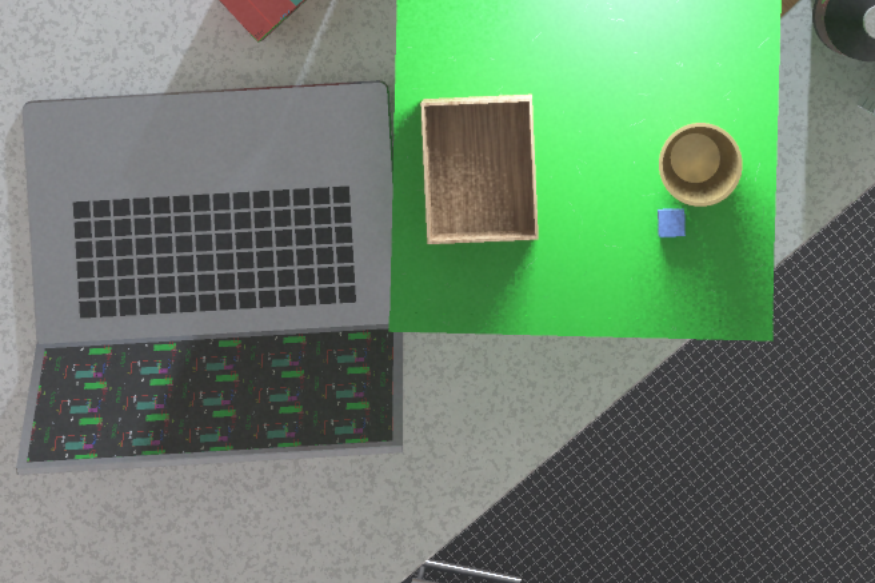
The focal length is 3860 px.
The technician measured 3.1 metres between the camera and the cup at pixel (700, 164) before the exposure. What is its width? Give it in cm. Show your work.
Distance = 310.0 cm (as stated)
Edge pixels: (671, 193), (729, 135)
Span in pixels = sqrt((729 - 671)^2 + (193 - 135)^2) = 82 px
True span = distance * span in pixels / focal length = 310.0 * 82 / 3860 = 6.6 cm
